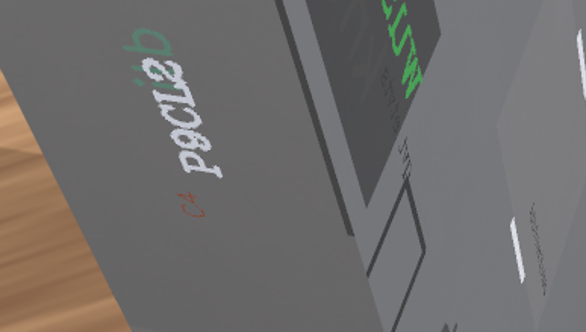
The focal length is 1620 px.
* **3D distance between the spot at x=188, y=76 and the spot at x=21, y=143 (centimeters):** 22.2
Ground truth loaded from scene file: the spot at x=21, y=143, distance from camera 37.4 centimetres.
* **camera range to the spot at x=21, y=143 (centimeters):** 37.4
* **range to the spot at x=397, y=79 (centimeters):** 17.4
